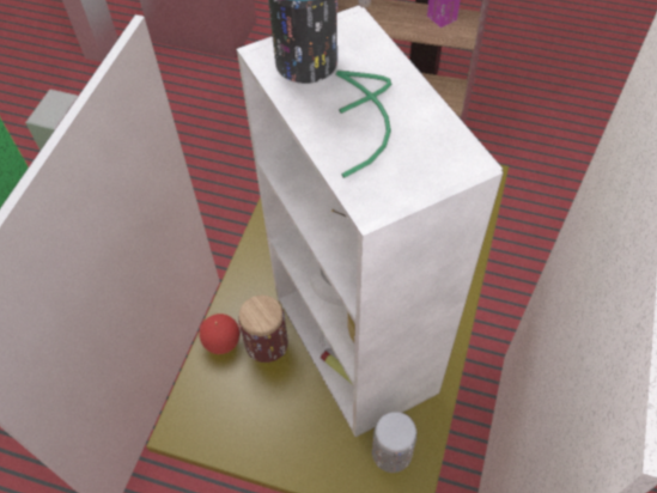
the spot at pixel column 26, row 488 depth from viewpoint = 215 cm.
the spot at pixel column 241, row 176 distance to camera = 281 cm.
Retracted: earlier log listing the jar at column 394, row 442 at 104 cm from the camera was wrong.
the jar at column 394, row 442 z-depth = 114 cm.
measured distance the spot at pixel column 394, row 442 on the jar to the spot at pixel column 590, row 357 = 33 cm.
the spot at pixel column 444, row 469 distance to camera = 215 cm.
